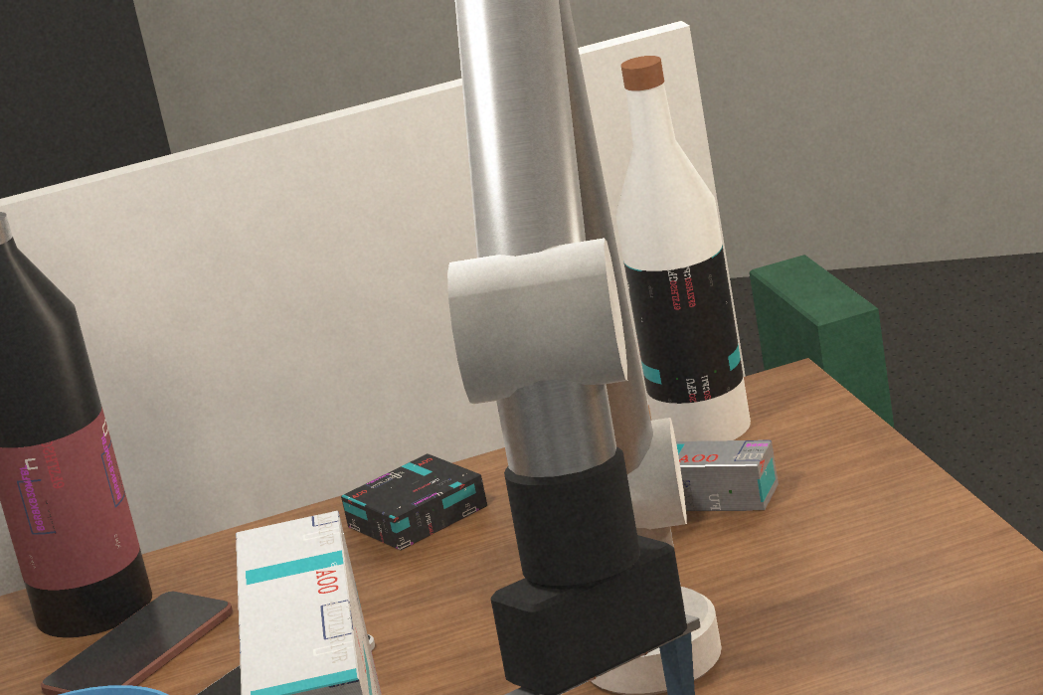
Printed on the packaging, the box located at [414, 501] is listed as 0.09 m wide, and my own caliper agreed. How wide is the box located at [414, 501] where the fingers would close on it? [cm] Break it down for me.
Real size = 9.0 cm (your figure)
So the width is 9.0 cm.
